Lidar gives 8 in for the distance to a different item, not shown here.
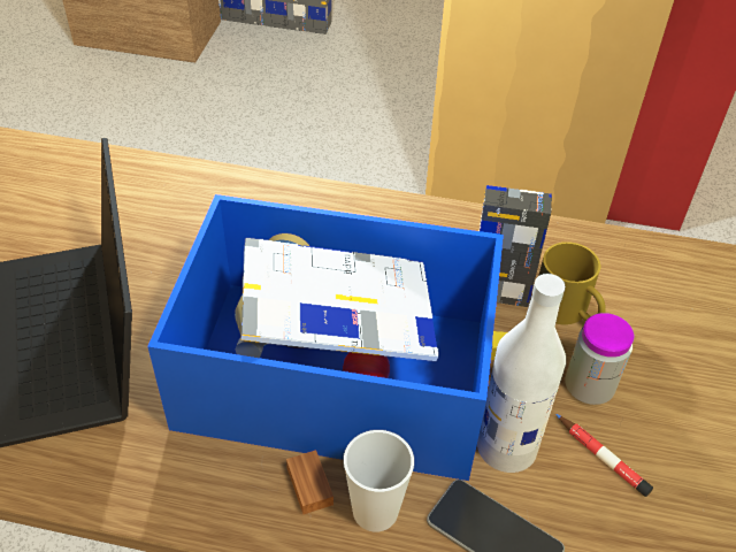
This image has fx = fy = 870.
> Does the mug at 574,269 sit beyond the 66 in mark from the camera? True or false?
false
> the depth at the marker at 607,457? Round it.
42 in
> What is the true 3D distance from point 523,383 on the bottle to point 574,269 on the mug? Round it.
14 in
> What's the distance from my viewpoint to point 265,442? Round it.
43 in
